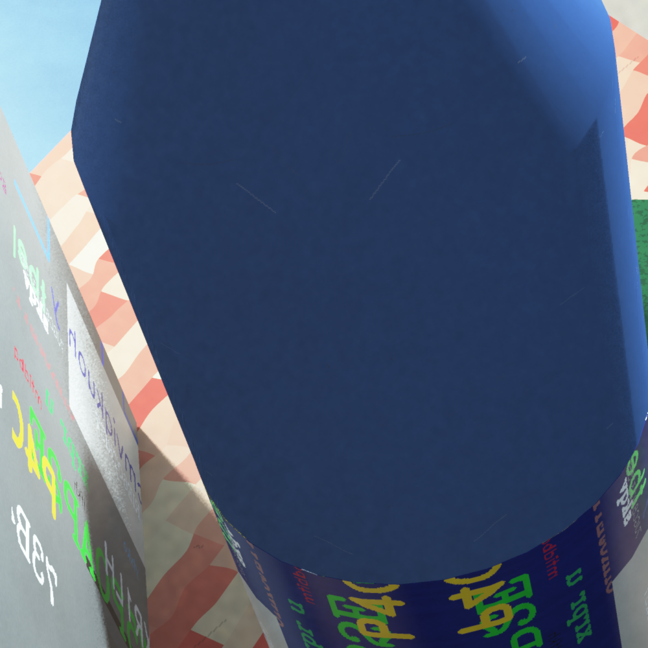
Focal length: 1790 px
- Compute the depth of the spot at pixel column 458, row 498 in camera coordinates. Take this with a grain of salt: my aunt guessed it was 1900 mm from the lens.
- That's 295 mm.
